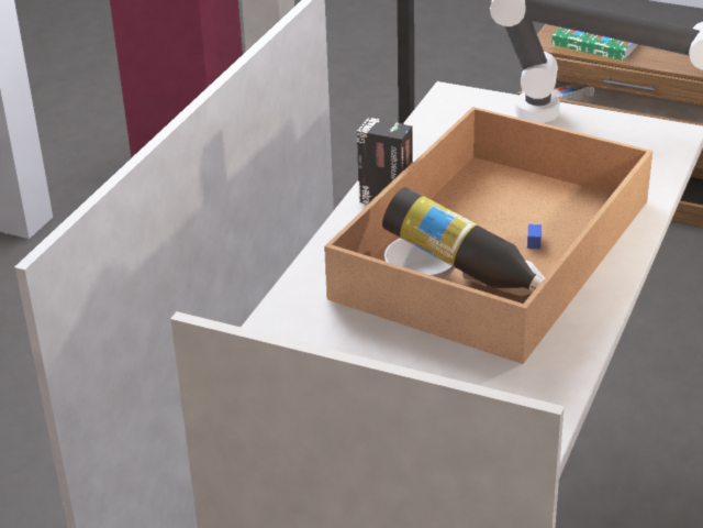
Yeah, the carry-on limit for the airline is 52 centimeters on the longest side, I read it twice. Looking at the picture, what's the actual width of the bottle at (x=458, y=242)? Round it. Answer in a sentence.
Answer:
It measures about 8 centimeters.
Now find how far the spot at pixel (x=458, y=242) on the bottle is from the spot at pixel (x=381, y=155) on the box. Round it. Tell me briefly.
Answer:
Around 36 centimeters.
